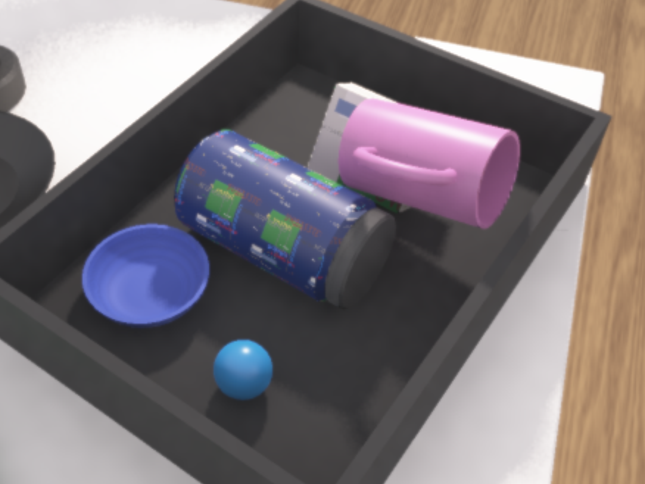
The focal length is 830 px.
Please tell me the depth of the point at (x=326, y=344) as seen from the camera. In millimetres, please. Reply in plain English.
The depth is 601 mm.
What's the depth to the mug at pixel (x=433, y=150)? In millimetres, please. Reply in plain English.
Approximately 567 mm.
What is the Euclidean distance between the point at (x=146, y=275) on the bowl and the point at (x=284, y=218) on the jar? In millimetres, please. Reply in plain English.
About 127 mm, straight-line.
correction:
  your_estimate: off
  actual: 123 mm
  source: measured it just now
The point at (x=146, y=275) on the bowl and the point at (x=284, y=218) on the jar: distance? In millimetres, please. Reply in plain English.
Using the given value, 123 mm.
